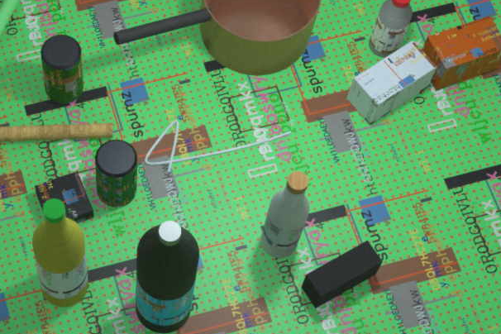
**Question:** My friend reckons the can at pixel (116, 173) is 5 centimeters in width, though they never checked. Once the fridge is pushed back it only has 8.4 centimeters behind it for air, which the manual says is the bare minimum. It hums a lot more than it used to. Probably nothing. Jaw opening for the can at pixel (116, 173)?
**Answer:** 6 centimeters, roughly.

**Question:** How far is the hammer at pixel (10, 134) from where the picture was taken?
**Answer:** I'd estimate 196 centimeters.

